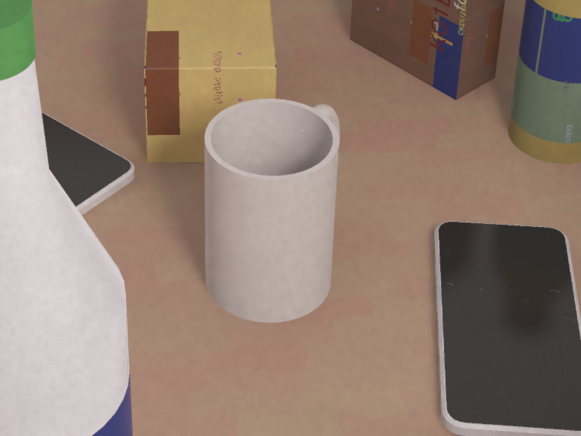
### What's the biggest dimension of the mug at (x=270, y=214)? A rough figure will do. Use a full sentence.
The span of the mug at (x=270, y=214) along its longest direction is 0.11 m.

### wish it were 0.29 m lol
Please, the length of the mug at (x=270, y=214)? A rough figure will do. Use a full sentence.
The true length of the mug at (x=270, y=214), not its pixel size, is 0.11 m.

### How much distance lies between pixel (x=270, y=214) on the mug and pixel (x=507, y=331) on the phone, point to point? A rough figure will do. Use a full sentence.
The 3D distance between pixel (x=270, y=214) on the mug and pixel (x=507, y=331) on the phone comes to 0.13 m.

